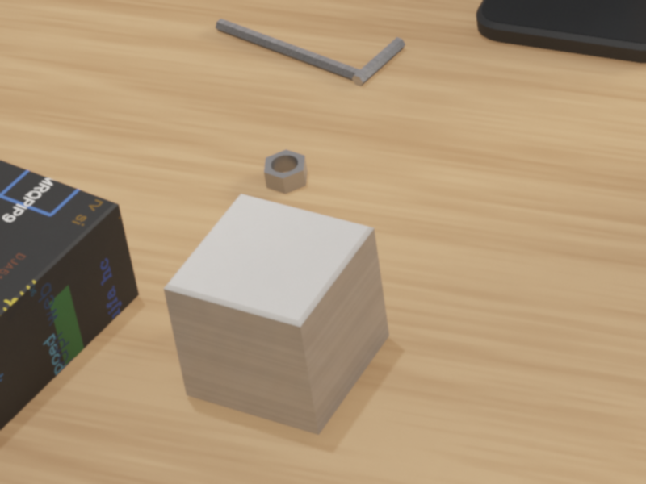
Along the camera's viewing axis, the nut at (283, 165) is 82.4cm out.
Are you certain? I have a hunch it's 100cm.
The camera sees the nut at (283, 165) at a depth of 82.4cm.
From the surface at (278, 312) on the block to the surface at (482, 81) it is 17.3cm.
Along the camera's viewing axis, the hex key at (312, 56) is 86.5cm out.
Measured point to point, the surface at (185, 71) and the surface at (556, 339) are 19cm apart.
